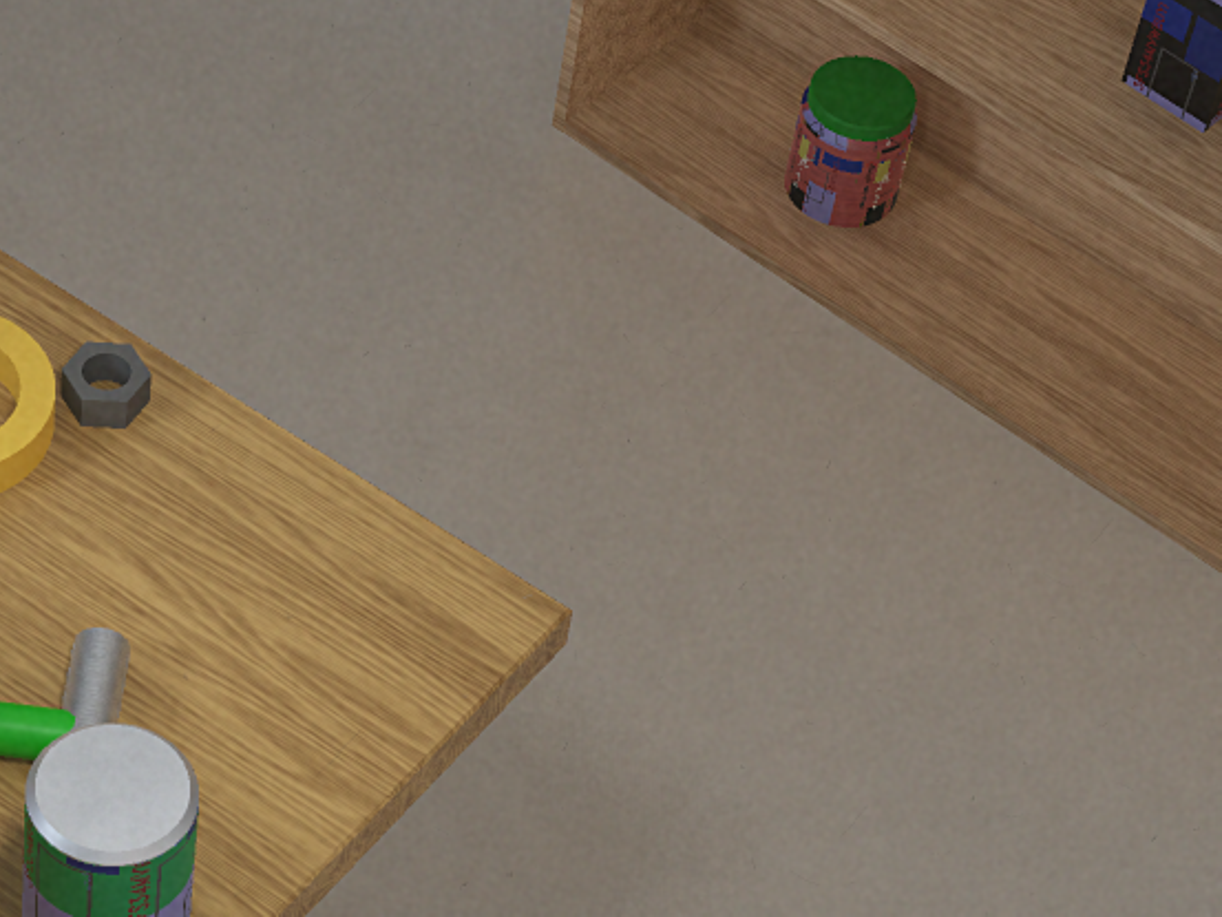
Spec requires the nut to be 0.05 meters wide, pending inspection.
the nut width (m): 0.04
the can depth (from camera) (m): 1.66
